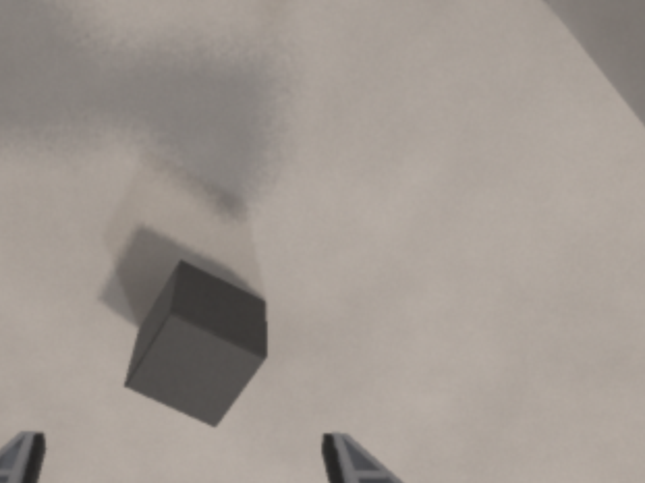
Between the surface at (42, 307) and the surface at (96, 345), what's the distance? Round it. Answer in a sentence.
I'd say 2 cm.
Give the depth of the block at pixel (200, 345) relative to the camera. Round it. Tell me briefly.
Somewhere near 21 cm.
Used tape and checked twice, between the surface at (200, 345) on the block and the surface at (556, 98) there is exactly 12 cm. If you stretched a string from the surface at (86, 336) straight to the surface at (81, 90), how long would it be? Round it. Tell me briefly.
Straight line: 9 cm.
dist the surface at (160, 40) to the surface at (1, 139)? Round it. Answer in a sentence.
It comes to 6 cm.
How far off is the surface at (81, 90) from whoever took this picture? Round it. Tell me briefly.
20 cm from the camera.
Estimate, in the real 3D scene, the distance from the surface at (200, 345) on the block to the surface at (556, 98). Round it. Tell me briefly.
12 cm, as you mentioned.
